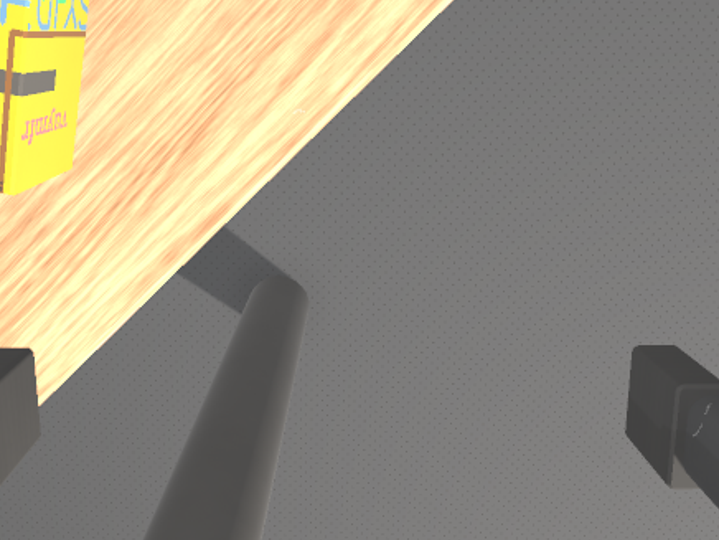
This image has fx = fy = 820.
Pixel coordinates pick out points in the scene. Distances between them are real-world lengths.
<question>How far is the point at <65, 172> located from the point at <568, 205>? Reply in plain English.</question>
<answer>Roughly 1007 millimeters.</answer>
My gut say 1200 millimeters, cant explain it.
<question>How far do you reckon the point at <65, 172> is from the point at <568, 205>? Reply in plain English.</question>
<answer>About 1007 millimeters apart.</answer>
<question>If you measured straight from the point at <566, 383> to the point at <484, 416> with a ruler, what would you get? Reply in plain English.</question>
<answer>About 133 millimeters, straight-line.</answer>
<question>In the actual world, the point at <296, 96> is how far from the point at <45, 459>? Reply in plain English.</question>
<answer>I'd say 1211 millimeters.</answer>
